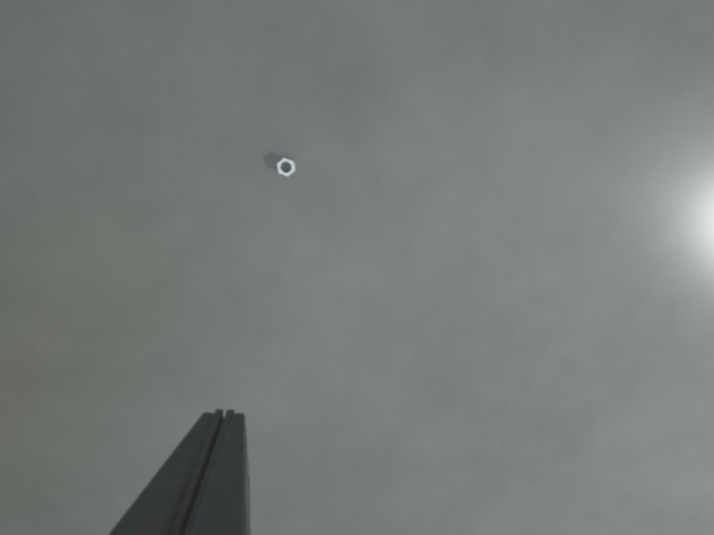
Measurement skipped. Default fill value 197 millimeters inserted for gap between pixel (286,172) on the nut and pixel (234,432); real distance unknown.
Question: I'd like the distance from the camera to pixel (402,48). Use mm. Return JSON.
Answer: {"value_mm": 300}

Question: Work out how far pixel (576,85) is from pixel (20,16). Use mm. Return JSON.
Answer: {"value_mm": 303}

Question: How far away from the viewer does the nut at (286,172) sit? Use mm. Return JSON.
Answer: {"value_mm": 324}

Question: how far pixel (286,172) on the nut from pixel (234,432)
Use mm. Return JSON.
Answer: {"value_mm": 240}

